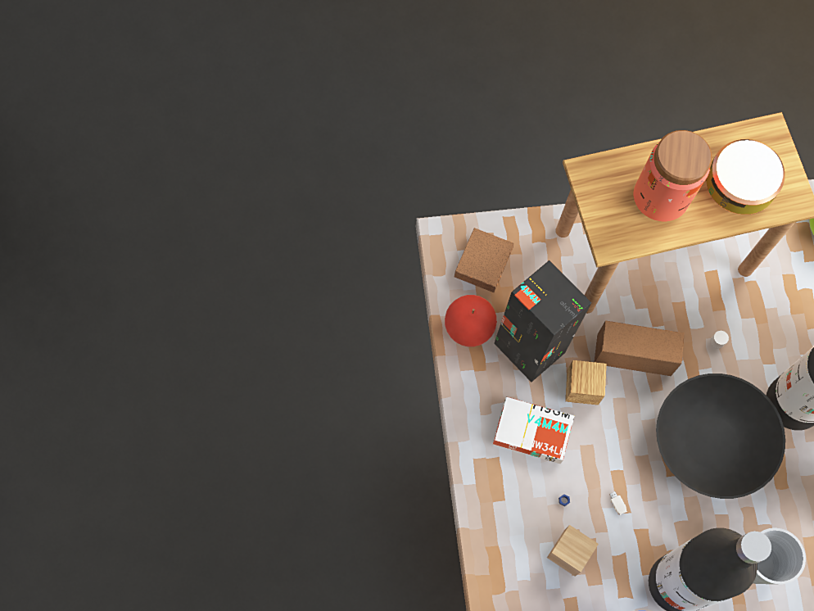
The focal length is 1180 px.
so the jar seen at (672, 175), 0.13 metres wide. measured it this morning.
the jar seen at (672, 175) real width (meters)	0.13
